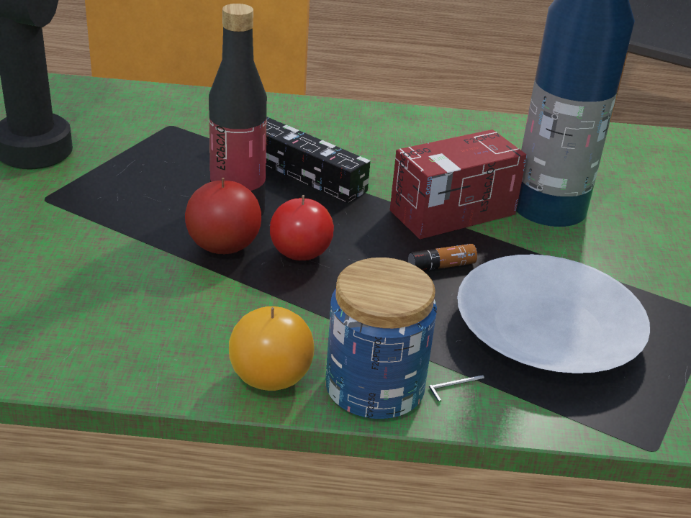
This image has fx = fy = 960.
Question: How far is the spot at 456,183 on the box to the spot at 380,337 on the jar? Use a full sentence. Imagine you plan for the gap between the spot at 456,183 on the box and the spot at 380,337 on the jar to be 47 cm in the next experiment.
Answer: A string stretched from the spot at 456,183 on the box to the spot at 380,337 on the jar would measure 31.7 cm.

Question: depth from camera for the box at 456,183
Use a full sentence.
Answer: The range from the camera to the box at 456,183 is 102.2 cm.

